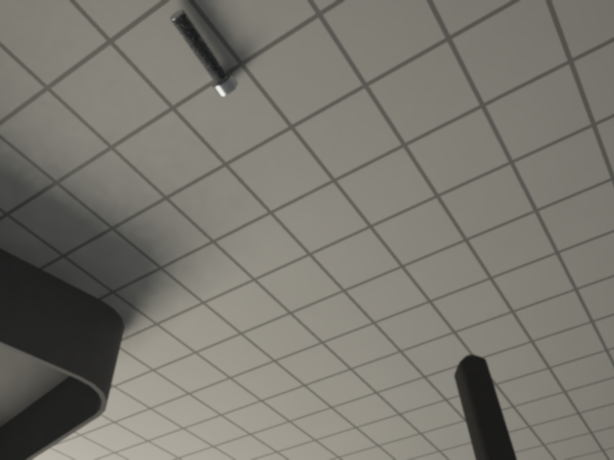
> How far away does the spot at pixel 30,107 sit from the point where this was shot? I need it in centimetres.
Looks like 23.4 centimeters.
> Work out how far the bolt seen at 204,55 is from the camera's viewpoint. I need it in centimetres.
The camera is 21.4 centimeters from the bolt seen at 204,55.
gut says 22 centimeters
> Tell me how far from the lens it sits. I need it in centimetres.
The bolt seen at 204,55 sits about 21.4 centimeters away.
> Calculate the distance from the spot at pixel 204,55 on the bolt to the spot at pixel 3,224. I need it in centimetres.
Roughly 14.2 centimeters.
